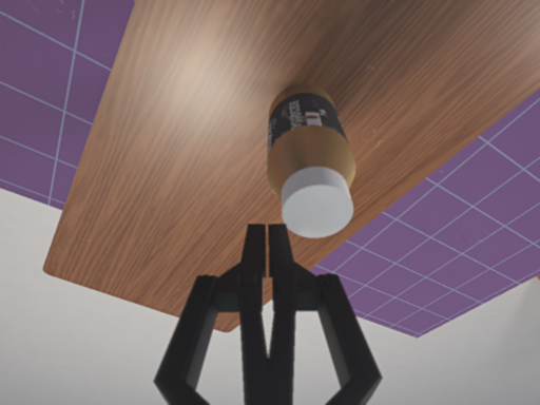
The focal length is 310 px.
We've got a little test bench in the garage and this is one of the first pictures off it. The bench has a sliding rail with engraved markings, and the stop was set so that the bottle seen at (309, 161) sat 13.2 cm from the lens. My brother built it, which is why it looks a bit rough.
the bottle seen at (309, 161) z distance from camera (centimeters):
13.2
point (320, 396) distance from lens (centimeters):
232.1
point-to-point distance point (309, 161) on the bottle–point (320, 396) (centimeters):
266.9
